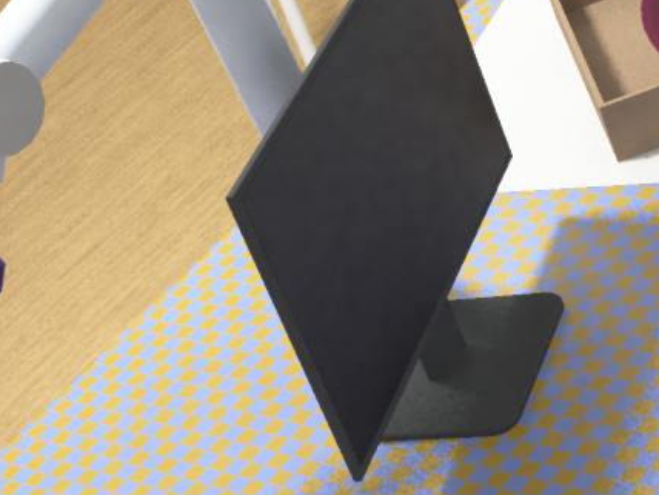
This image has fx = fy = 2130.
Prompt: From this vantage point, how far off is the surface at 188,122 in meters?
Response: 4.34 meters.

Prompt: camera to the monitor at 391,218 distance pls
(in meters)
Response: 2.06 meters.

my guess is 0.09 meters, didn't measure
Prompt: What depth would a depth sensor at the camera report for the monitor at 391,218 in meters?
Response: 2.06 meters.

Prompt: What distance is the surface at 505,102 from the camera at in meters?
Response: 2.62 meters.

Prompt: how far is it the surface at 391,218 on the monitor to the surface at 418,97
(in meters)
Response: 0.15 meters.

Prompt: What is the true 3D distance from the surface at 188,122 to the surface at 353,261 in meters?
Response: 2.4 meters.

